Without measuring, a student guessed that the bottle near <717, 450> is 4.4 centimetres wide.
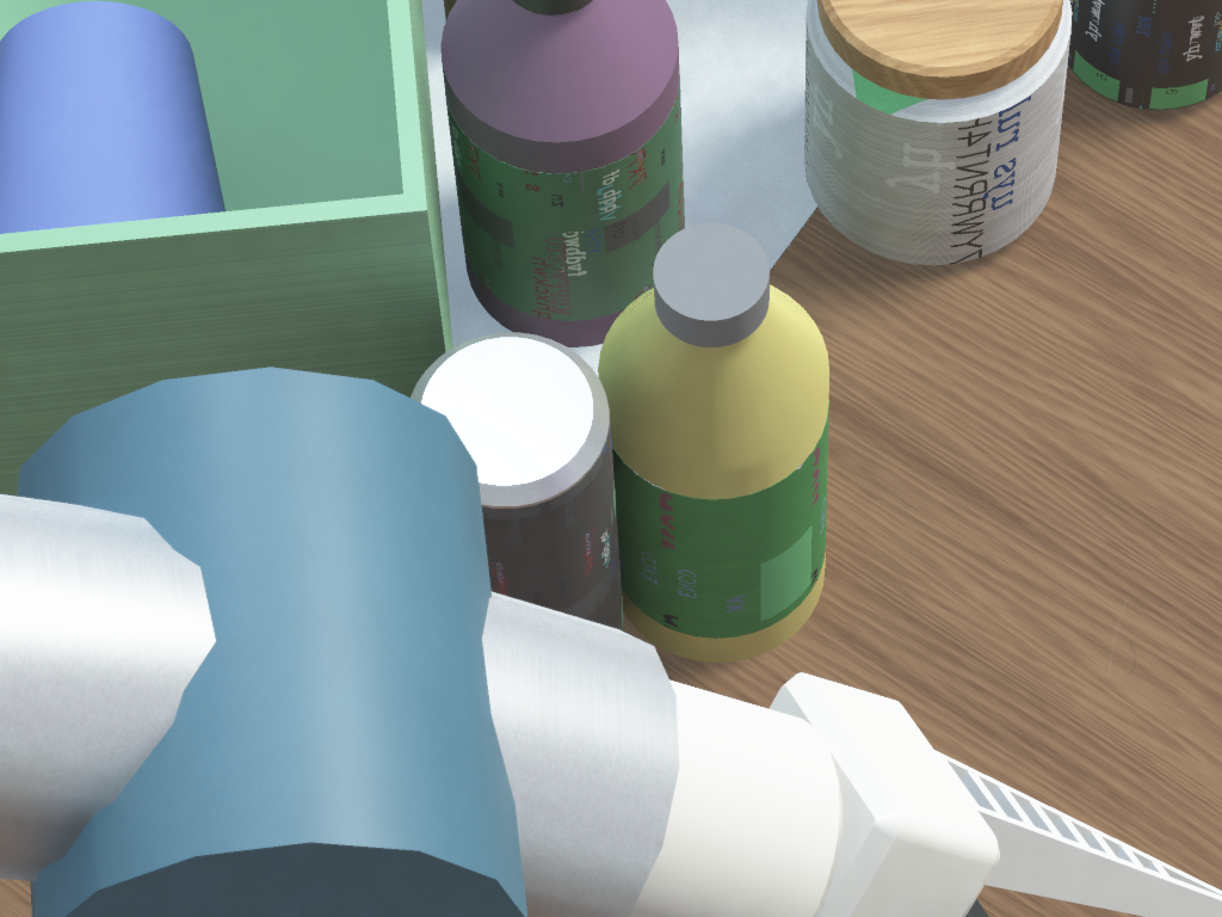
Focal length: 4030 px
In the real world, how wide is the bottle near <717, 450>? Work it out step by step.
Distance ≈ 108.1 cm
Endpoints: (612, 442), (827, 442)
Apparent span = 827 - 612 = 215 px
Real span = distance * apparent span / focal length = 108.1 * 215 / 4030 = 5.8 cm
